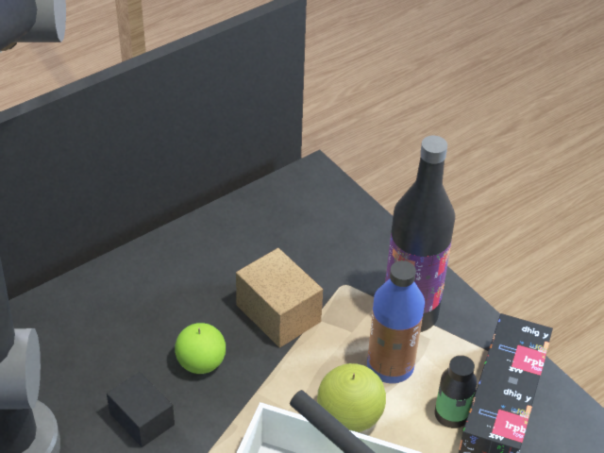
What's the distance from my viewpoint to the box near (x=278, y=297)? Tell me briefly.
The depth is 4.8 feet.
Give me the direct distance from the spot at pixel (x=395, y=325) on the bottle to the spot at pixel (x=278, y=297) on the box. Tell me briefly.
0.6 feet or so.
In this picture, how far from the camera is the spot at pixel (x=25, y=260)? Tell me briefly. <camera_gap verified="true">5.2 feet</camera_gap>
5.2 feet from the camera.
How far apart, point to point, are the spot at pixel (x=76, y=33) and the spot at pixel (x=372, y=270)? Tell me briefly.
6.3 feet
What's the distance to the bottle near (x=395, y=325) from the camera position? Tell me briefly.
4.5 feet.
